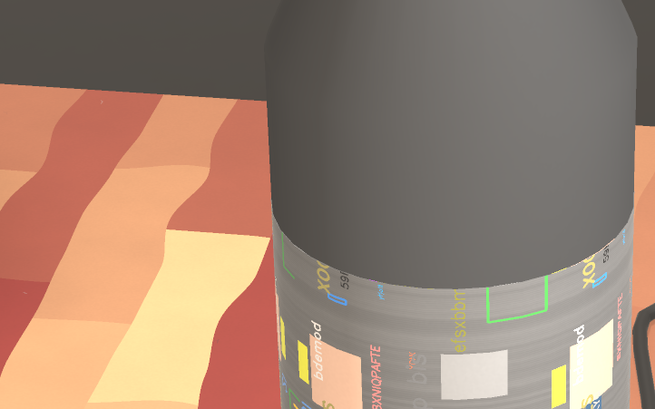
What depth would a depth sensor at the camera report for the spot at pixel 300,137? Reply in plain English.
I'd say 22.6 inches.
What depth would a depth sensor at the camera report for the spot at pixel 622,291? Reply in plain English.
Depth: 23.6 inches.
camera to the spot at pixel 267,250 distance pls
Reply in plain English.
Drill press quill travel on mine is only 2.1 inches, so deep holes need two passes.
Roughly 34.8 inches from the viewpoint.
